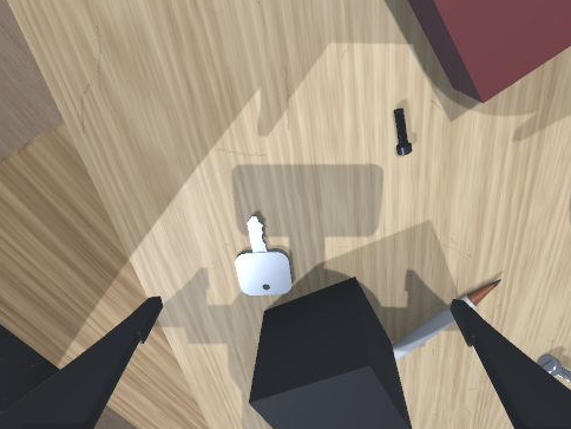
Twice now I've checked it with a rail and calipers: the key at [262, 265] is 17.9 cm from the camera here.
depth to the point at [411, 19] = 12.7 cm.
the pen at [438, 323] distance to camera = 18.5 cm.
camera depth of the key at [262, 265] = 17.9 cm.
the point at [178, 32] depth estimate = 13.5 cm.
